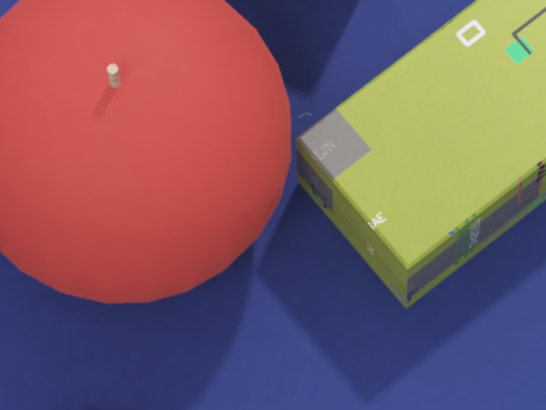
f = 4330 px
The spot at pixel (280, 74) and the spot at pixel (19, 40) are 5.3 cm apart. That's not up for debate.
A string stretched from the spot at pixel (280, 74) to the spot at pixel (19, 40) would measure 5.3 cm.
